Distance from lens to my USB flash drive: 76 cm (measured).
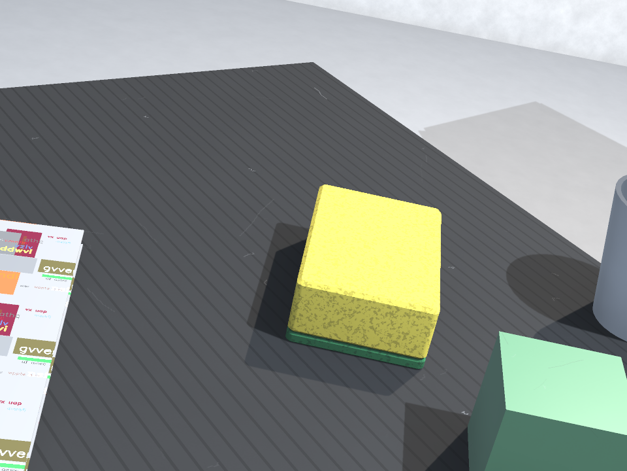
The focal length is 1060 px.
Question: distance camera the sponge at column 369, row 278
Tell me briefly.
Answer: 54.3 cm or so.

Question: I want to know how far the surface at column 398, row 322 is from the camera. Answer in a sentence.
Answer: The camera is 53.4 cm from the surface at column 398, row 322.

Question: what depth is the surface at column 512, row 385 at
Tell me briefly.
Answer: Around 45.2 cm.

